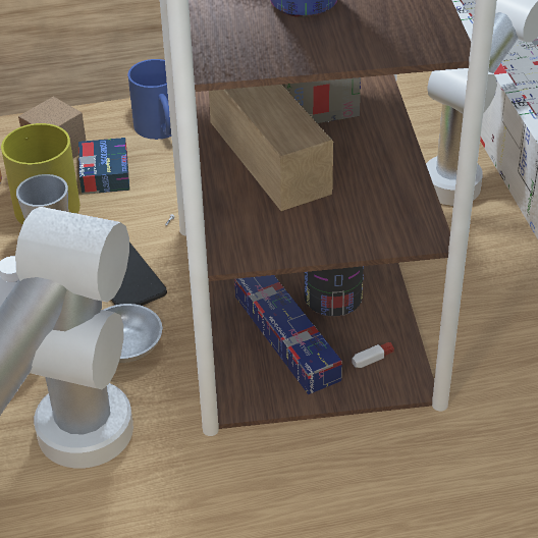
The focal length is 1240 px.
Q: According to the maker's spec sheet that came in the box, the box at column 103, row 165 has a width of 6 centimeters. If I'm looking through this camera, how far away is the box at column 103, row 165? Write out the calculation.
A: Real size = 6.0 cm (as stated)
Endpoints: (79, 168), (127, 163)
Size in pixels = sqrt((127 - 79)^2 + (168 - 163)^2) = 48 px
Depth = focal length * real size / size in pixels = 1240 * 6.0 / 48 = 155.0 cm
